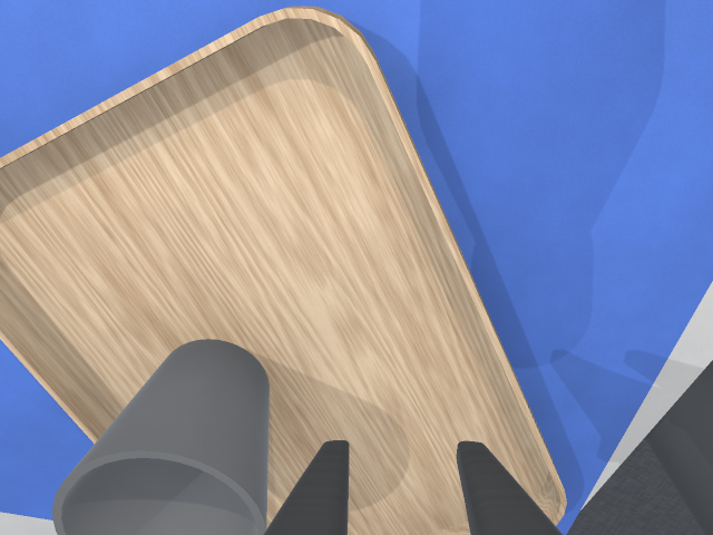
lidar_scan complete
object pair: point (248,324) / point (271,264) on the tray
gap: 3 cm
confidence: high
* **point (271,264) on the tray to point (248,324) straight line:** 3 cm
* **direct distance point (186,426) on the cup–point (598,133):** 17.2 cm
